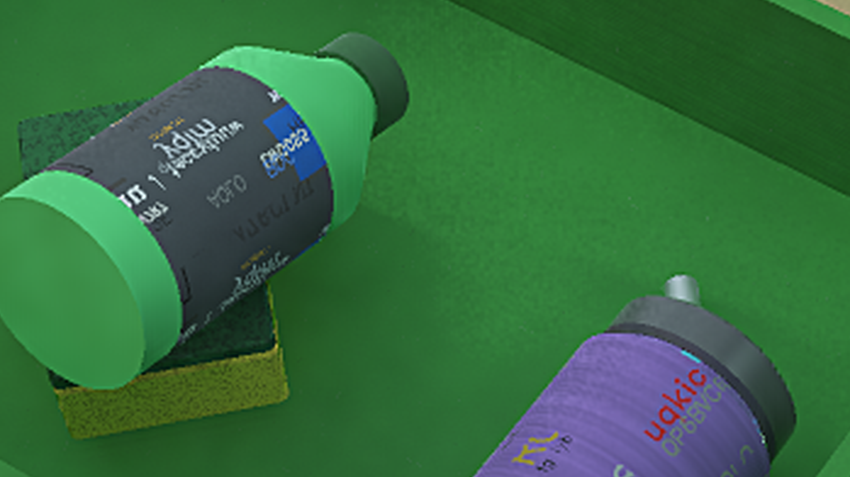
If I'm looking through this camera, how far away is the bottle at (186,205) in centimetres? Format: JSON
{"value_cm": 77.2}
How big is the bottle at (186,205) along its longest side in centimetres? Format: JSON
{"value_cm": 14}
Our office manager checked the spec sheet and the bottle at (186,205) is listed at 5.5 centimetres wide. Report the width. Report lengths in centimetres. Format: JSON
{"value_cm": 5.5}
